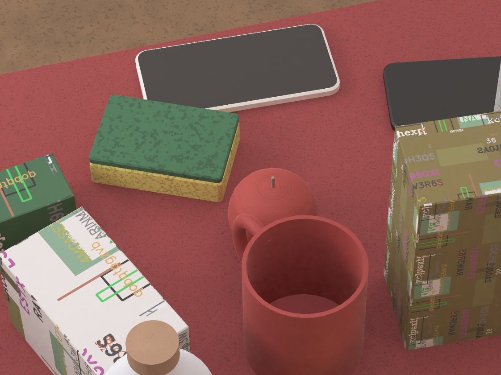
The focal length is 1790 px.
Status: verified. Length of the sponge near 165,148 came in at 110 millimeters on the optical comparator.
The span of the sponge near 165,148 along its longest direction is 110 millimeters.
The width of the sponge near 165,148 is 74 millimeters.
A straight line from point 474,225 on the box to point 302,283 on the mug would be 174 millimeters long.
